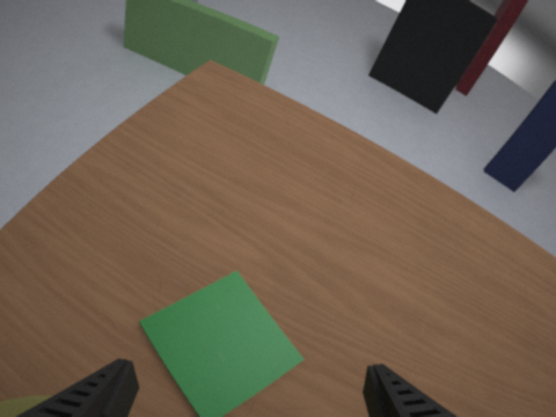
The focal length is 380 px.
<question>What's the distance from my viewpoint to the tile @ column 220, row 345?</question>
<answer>212 mm</answer>
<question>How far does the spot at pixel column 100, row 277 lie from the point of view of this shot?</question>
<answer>219 mm</answer>
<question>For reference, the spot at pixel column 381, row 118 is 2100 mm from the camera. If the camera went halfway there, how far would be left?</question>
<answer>1050 mm</answer>
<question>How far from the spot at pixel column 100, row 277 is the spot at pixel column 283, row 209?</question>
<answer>141 mm</answer>
